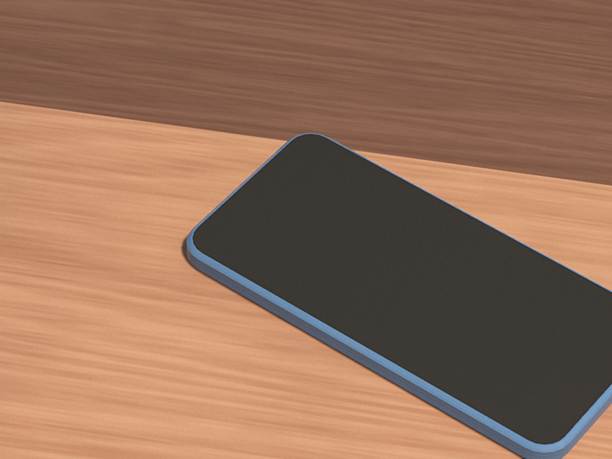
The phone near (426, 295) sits 36 in from the camera.
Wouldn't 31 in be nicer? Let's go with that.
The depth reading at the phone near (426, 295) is 36 in.
